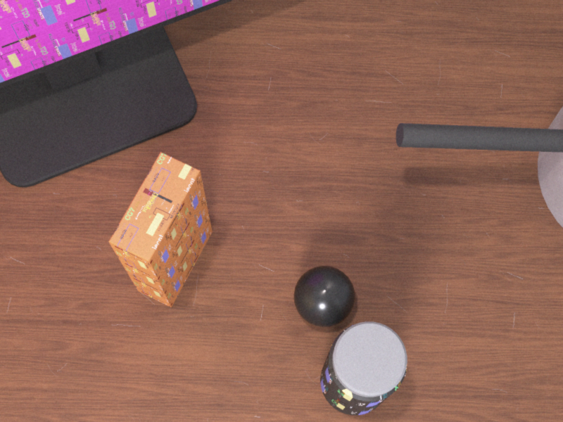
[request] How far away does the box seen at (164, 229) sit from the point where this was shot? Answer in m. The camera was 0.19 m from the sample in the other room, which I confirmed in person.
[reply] 0.745 m
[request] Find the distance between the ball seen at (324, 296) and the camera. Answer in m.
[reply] 0.855 m
